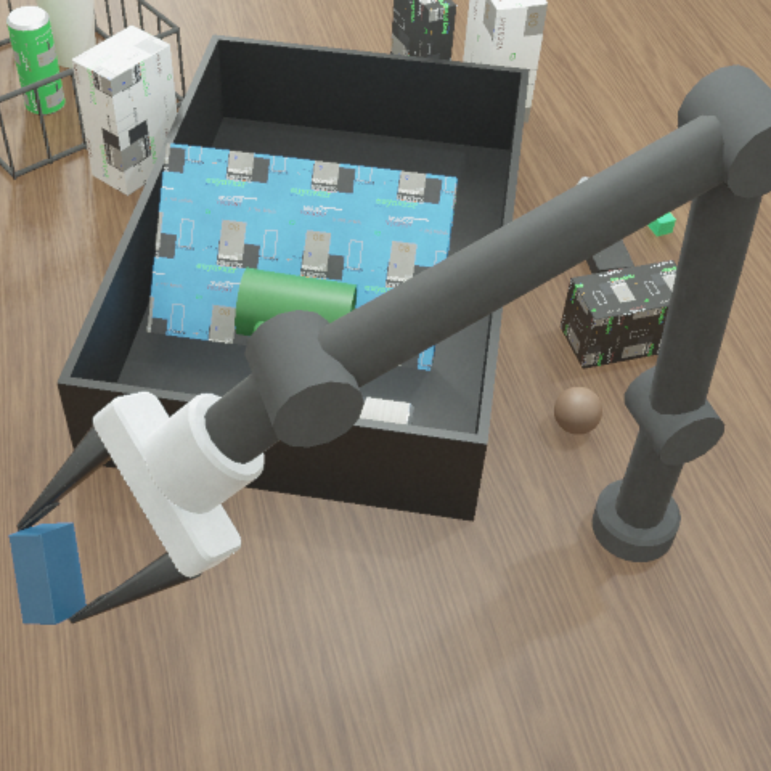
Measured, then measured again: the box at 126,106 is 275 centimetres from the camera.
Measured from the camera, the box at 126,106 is 275 centimetres away.
